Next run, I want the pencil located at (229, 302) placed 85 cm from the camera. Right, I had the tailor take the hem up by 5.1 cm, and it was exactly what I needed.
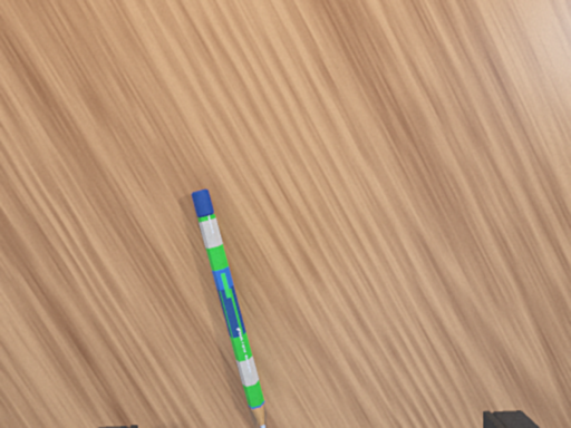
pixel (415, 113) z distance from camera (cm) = 23.7
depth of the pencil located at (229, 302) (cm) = 23.4
